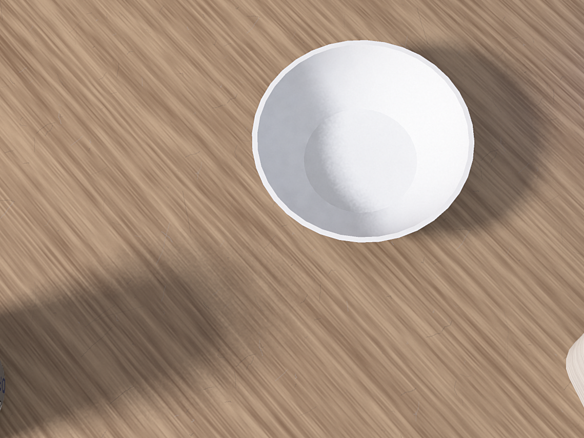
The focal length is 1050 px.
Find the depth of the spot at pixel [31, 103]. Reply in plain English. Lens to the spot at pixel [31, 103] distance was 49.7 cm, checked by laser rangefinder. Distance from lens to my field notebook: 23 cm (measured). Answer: Relative to the camera, the spot at pixel [31, 103] sits at a depth of 49.7 cm.
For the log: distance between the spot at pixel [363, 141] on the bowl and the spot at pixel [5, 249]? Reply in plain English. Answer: The distance from the spot at pixel [363, 141] on the bowl to the spot at pixel [5, 249] is 16.9 cm.
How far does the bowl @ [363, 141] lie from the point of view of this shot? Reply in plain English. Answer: Measured from the camera, the bowl @ [363, 141] is 48.4 cm away.
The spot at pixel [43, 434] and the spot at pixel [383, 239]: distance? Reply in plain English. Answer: In the real scene, the spot at pixel [43, 434] and the spot at pixel [383, 239] are separated by 16.5 cm, point to point.
